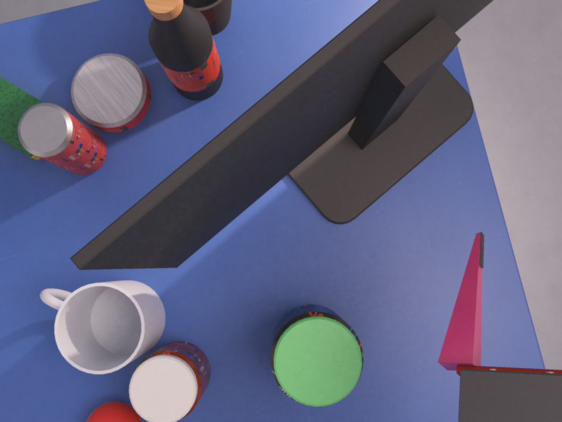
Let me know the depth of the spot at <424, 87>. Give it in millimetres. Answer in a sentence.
The spot at <424, 87> sits 766 mm from the camera.
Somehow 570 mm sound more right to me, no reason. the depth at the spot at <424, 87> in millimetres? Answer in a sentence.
The z-distance from the camera to the spot at <424, 87> is 766 mm.
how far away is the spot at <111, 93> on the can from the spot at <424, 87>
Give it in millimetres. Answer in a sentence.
In the real scene, the spot at <111, 93> on the can and the spot at <424, 87> are separated by 355 mm, point to point.
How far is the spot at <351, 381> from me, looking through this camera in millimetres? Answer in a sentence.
The depth of the spot at <351, 381> is 604 mm.
